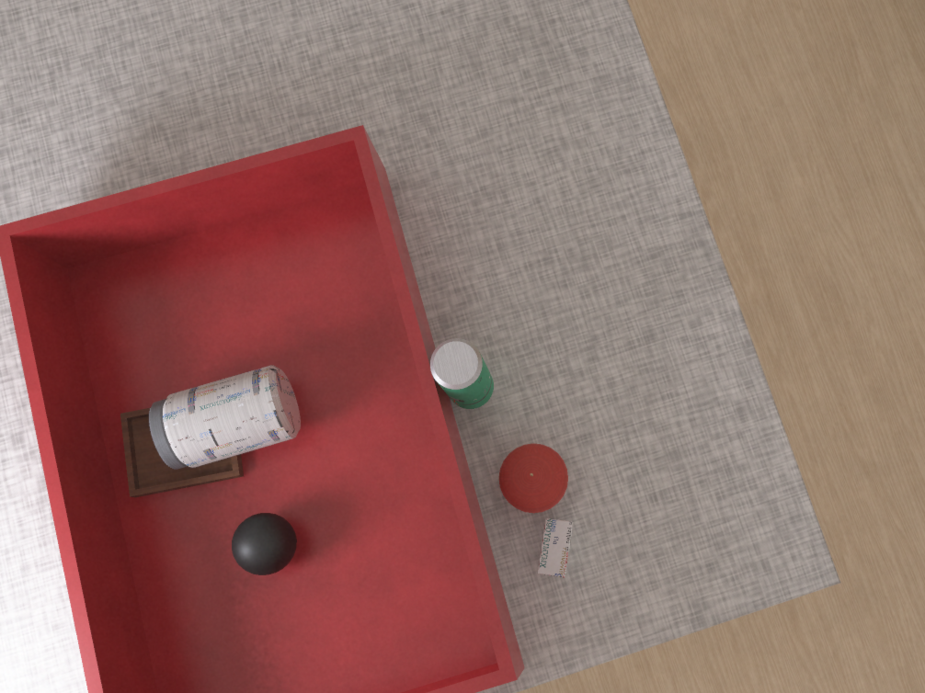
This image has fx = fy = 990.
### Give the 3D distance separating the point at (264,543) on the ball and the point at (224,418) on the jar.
0.137 m

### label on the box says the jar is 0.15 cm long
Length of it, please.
Roughly 0.15 m. The 0.15 cm figure must have the wrong number or unit.

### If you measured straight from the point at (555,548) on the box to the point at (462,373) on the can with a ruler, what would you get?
0.224 m

